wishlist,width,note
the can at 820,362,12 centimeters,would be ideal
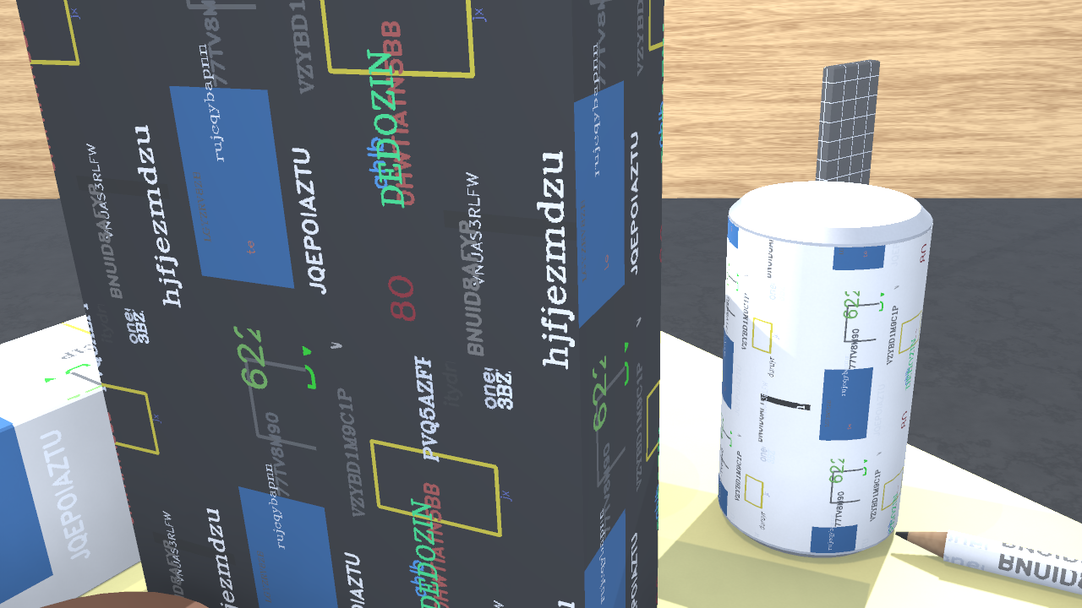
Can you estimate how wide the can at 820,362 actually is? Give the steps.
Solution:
Distance ≈ 33.1 cm
Edge pixels: (722, 357), (914, 379)
Size in the image = √((914 − 722)² + (379 − 357)²) = 193 px
Focal length ≈ 970 px
Actual size = distance × size in the image ÷ focal length = 33.1 × 193 ÷ 970 = 6.6 cm
